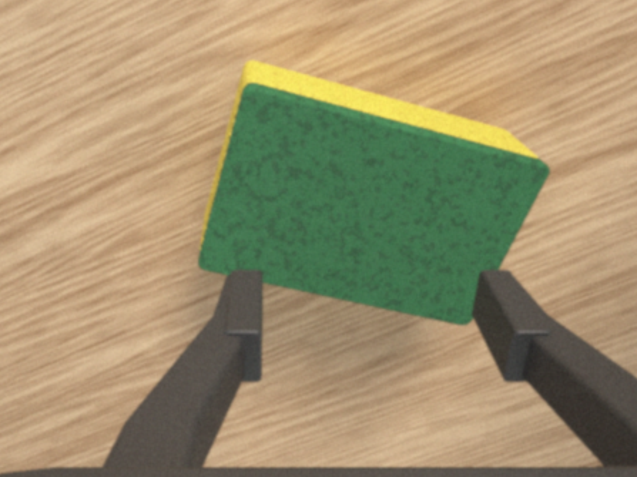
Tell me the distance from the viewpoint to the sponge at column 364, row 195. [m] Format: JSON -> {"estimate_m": 0.172}
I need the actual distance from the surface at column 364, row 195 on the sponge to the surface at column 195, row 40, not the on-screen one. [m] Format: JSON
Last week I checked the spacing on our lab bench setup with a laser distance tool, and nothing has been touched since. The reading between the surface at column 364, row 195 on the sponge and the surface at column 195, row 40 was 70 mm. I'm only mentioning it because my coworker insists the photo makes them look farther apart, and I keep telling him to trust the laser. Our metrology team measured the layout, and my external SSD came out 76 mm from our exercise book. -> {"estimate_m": 0.07}
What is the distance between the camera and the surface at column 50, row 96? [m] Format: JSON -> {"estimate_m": 0.179}
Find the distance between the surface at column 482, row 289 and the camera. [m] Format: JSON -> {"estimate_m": 0.147}
